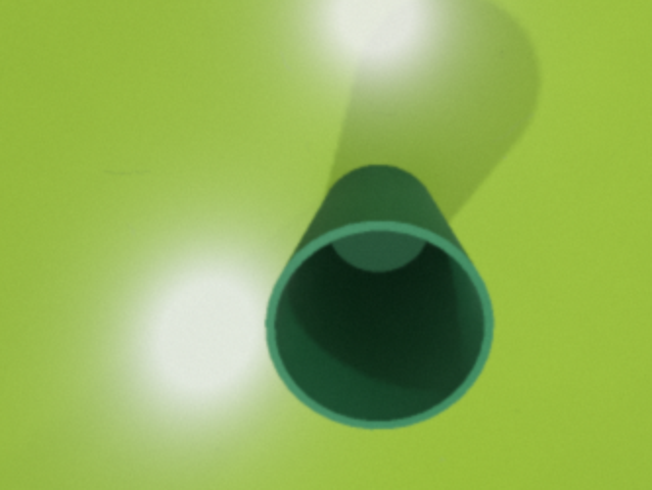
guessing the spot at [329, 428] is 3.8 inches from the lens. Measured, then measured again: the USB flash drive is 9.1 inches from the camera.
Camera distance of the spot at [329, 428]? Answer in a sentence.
The range from the camera to the spot at [329, 428] is 15.3 inches.
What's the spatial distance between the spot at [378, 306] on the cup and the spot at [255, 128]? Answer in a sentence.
The 3D distance between the spot at [378, 306] on the cup and the spot at [255, 128] comes to 3.5 inches.
